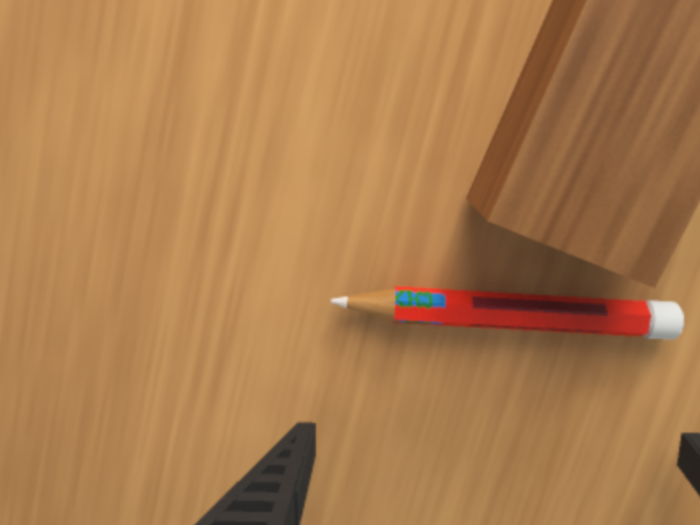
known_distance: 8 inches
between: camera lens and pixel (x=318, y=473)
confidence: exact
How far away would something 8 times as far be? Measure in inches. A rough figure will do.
64 inches.

